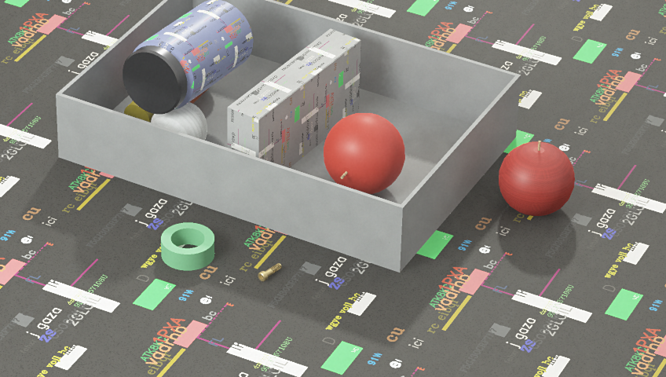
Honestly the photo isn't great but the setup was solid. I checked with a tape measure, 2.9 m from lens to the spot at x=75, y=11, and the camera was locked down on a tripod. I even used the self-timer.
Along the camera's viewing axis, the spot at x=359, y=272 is 2.53 m out.
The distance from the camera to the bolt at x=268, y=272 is 2.51 m.
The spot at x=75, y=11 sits 2.9 m from the camera.
